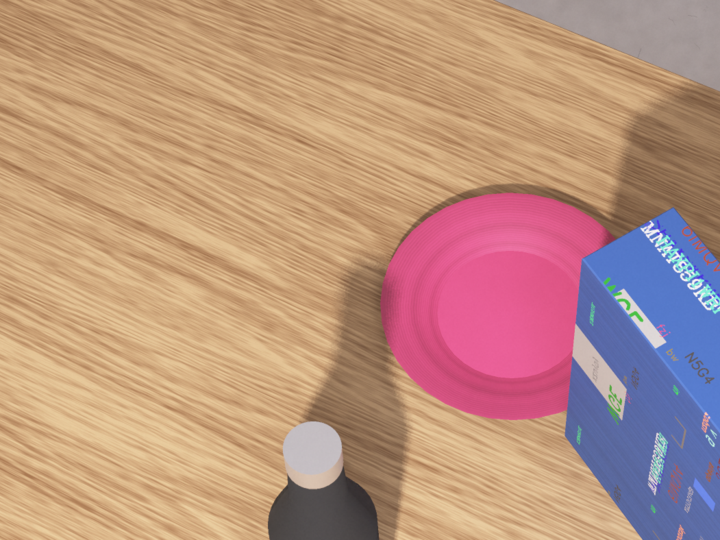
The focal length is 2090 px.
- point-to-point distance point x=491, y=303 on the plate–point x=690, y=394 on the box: 11.6 inches
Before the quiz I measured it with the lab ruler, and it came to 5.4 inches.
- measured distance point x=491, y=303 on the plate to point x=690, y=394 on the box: 5.4 inches
